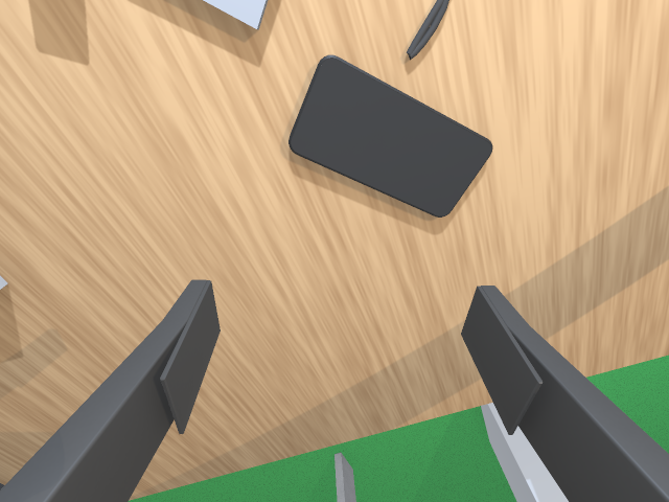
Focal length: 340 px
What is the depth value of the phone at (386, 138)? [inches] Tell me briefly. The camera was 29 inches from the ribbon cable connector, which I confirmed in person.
About 9.8 inches.
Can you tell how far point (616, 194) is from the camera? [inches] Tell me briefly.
Point (616, 194) sits about 11.6 inches away.
